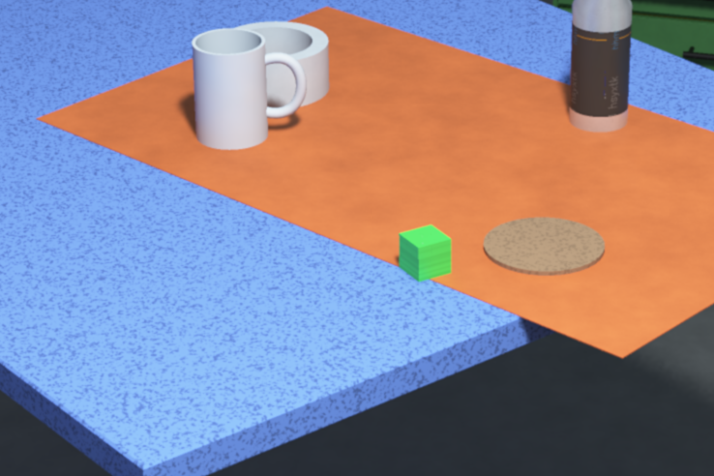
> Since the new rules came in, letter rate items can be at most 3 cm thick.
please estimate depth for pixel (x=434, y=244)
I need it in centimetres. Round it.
189 cm
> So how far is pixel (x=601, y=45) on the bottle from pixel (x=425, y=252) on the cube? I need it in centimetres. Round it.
34 cm
